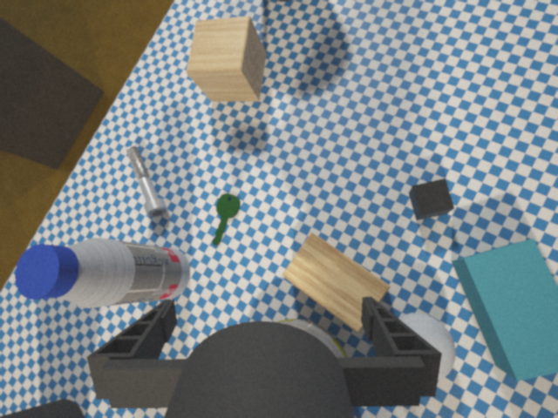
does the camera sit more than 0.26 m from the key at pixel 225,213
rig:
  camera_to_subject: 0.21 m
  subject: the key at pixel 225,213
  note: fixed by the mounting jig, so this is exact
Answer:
No
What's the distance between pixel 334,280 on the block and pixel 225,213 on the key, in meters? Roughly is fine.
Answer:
Approximately 0.08 m
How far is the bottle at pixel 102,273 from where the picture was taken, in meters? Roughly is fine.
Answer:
Approximately 0.14 m
